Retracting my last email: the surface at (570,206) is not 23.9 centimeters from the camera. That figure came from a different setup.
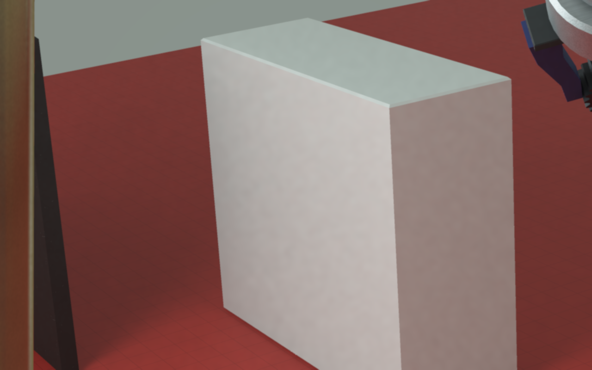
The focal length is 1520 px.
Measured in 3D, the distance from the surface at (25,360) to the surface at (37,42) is 220.6 centimeters.
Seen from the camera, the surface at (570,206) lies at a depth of 340.7 centimeters.
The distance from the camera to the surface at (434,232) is 240.5 centimeters.
